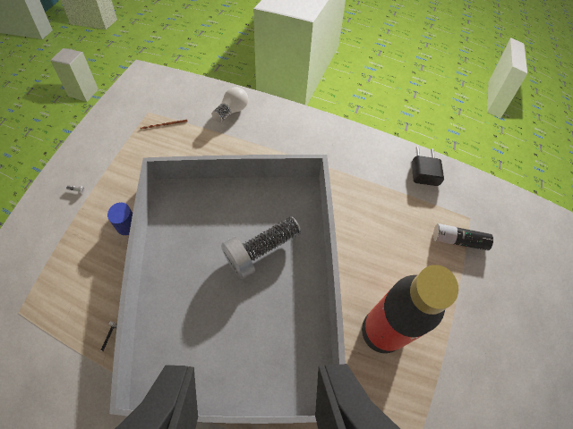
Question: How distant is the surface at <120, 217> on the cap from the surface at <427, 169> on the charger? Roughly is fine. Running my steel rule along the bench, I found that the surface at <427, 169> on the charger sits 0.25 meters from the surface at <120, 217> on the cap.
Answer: 0.25 meters

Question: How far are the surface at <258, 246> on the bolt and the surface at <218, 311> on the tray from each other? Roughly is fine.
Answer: 0.05 meters

